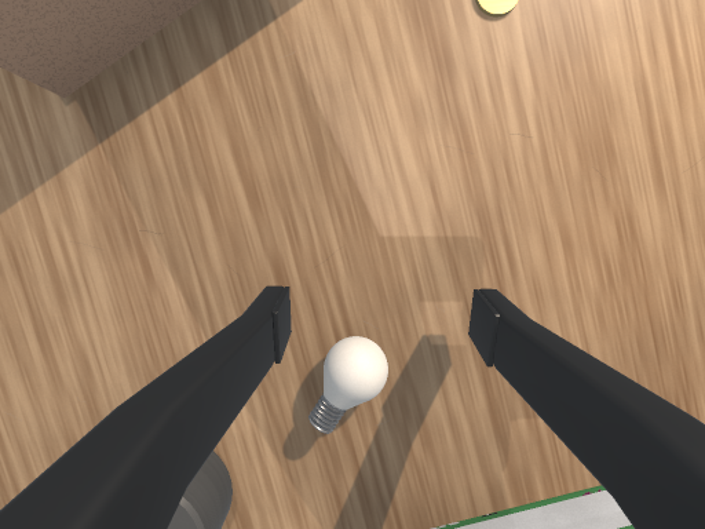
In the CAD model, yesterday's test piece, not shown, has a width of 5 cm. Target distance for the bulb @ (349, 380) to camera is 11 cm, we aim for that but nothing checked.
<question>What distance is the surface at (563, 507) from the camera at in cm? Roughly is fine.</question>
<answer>17 cm</answer>
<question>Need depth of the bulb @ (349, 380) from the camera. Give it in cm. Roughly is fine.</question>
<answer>14 cm</answer>
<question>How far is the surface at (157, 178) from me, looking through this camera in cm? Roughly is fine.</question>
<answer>16 cm</answer>
